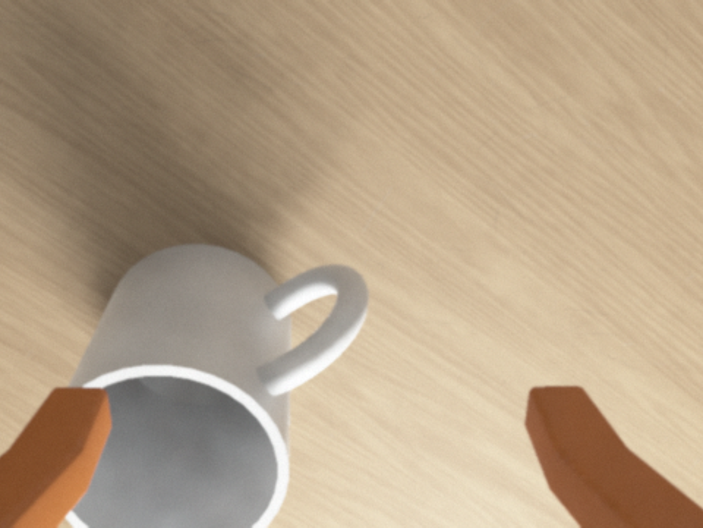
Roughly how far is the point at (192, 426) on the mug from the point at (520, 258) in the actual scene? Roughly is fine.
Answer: 14 centimeters
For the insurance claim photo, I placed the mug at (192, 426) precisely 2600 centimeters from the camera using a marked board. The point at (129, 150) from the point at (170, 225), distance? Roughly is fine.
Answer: 3 centimeters
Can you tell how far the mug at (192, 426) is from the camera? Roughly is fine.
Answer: About 30 centimeters, going by the photo. Is 2600 centimeters a typo?
